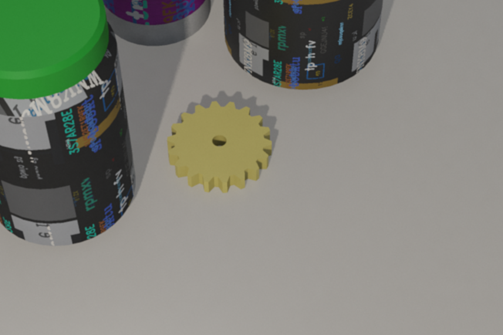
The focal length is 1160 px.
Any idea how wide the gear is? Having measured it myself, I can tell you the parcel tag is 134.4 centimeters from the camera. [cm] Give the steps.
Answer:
Depth: about 53.1 cm
Edge pixels: (168, 146), (271, 146)
Size in the image = 271 - 168 = 103 px
Actual size = depth * size in the image / focal length = 53.1 * 103 / 1160 = 4.7 cm
